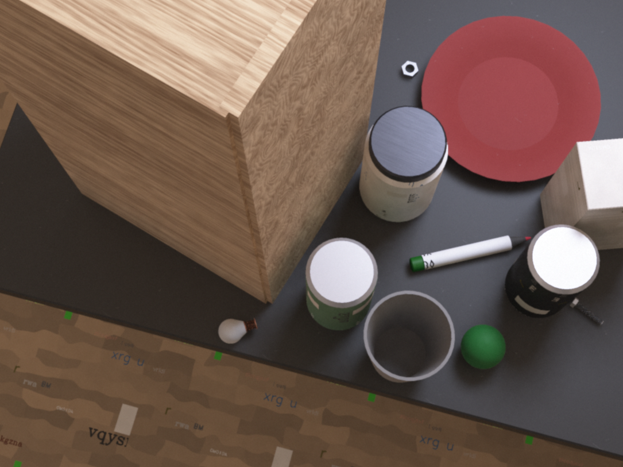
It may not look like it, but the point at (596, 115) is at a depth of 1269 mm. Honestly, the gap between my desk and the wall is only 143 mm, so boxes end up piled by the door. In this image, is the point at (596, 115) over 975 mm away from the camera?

yep

